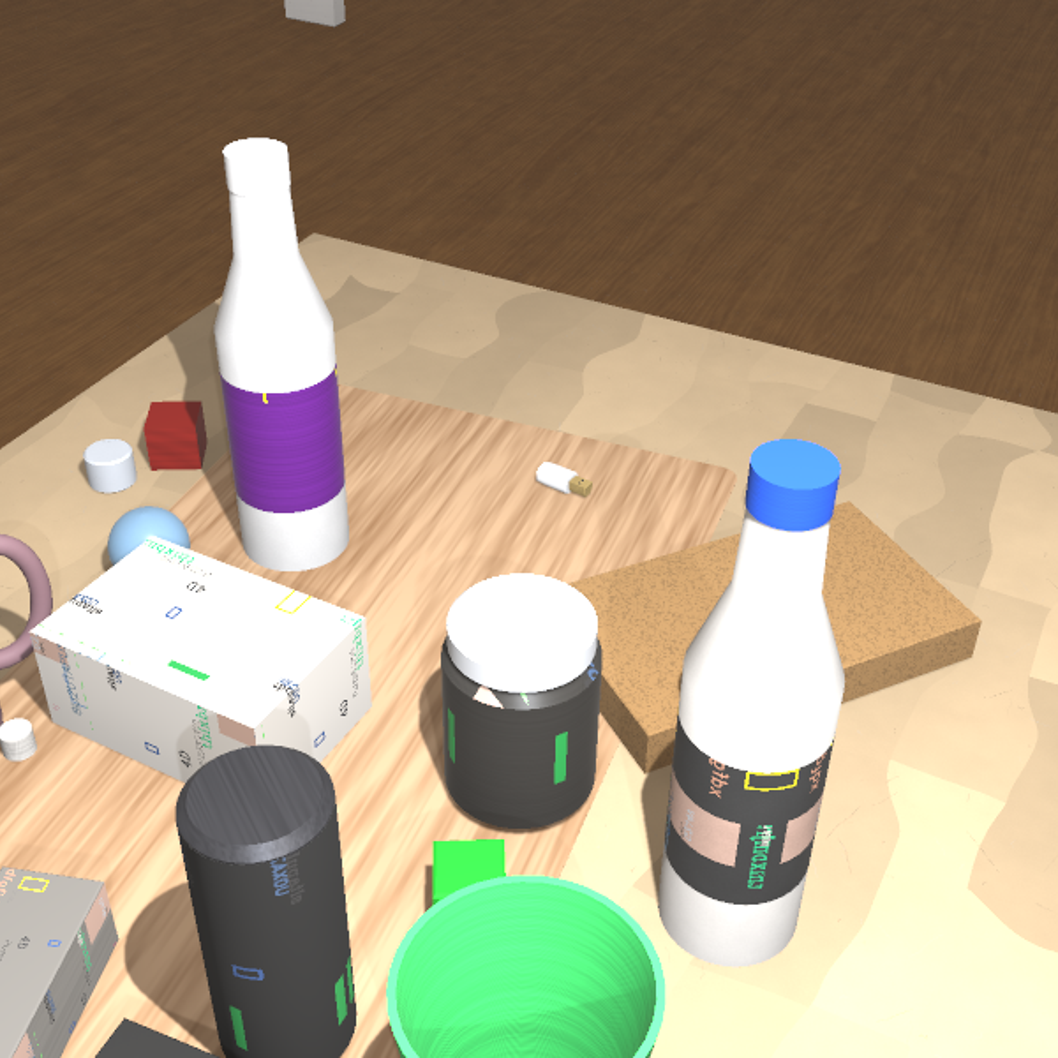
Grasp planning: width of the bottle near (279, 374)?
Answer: 5.7 centimetres
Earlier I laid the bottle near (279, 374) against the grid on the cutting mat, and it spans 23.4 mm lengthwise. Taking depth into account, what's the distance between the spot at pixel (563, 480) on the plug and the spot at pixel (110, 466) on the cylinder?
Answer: 26.5 centimetres
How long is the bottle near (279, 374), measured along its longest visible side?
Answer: About 23.4 centimetres, going by the photo. Is 23.4 mm a typo?
